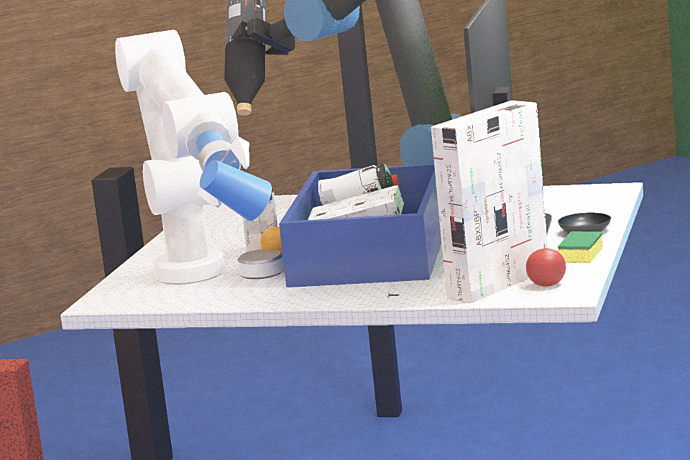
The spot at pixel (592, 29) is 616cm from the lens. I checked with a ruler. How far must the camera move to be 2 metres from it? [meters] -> 4.16
